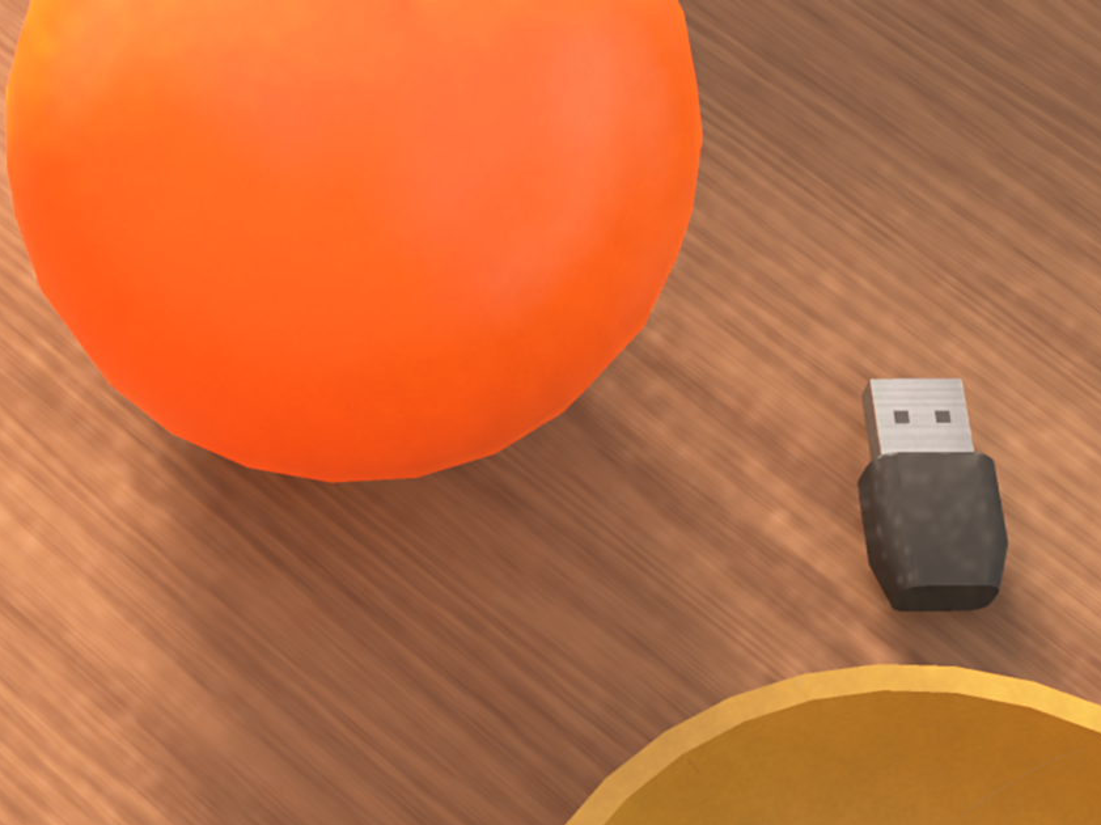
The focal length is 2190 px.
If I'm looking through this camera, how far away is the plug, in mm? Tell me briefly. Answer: 269mm or so.
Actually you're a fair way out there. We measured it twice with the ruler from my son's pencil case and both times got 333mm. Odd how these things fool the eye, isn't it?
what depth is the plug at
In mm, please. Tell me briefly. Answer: Based on your figure, 333mm.
